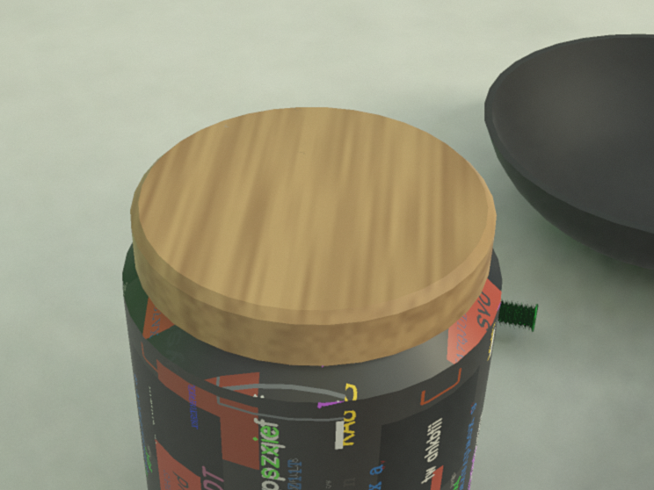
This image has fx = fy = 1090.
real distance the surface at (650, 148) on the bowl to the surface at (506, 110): 7cm
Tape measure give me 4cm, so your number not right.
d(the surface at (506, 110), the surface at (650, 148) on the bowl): 4cm
